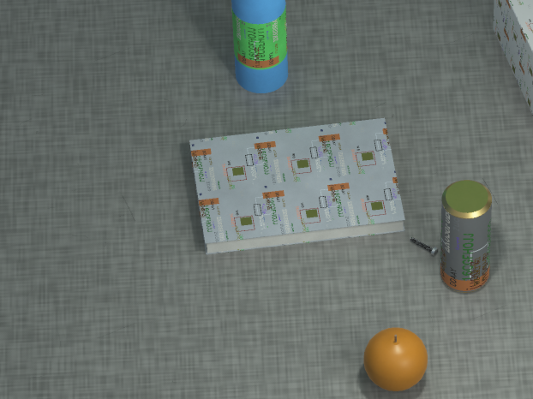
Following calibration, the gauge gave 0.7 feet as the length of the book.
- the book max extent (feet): 0.7
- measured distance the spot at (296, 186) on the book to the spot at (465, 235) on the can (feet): 0.8
